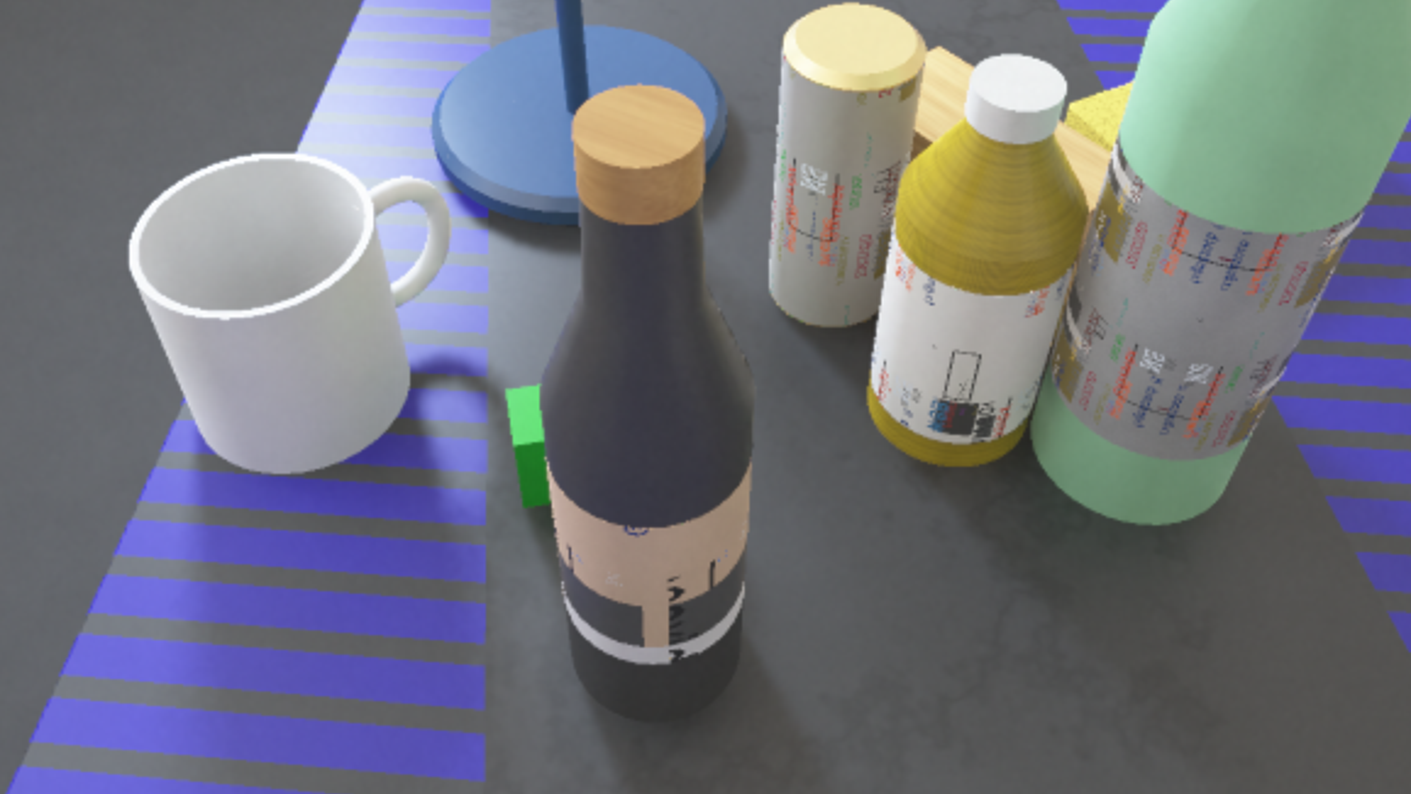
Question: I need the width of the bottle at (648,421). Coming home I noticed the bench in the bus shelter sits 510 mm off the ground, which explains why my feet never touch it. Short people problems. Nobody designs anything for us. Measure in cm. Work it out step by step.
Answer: Depth ≈ 34.9 cm
Edge pixels: (540, 404), (753, 404)
Apparent size = 753 - 540 = 213 px
Focal length ≈ 1300 px
Actual size = depth · apparent size / focal length = 34.9 · 213 / 1300 = 5.7 cm
